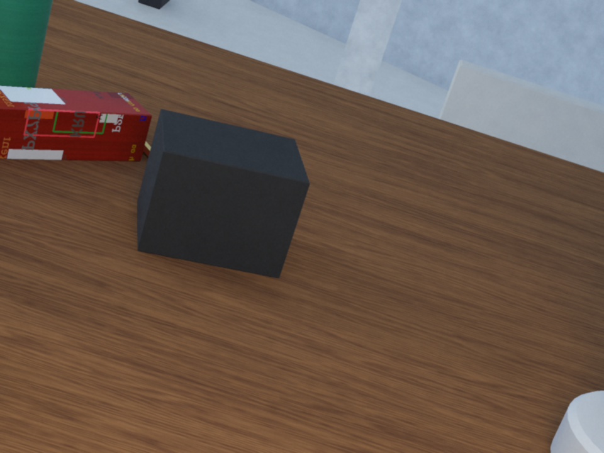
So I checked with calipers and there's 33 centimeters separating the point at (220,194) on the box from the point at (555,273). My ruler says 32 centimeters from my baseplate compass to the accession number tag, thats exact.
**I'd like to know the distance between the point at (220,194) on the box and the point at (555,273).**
33 centimeters.

